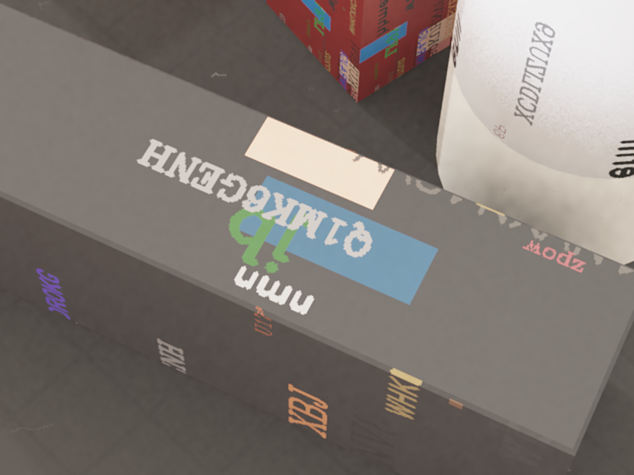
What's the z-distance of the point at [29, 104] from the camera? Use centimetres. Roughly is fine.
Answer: 30
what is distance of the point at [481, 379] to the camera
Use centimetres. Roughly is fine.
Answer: 27
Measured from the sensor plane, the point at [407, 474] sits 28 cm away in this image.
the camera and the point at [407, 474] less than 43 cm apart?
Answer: Yes.
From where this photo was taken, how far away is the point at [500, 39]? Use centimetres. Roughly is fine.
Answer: 25
